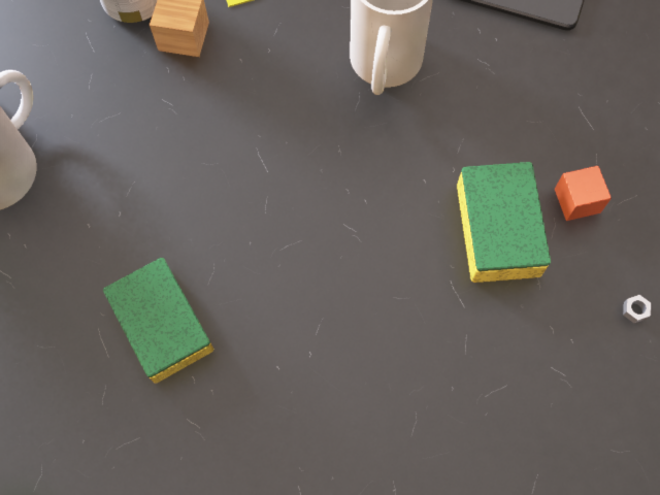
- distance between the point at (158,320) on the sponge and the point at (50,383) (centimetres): 10.6
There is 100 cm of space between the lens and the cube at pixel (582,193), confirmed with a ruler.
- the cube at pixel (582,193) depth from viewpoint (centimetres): 100
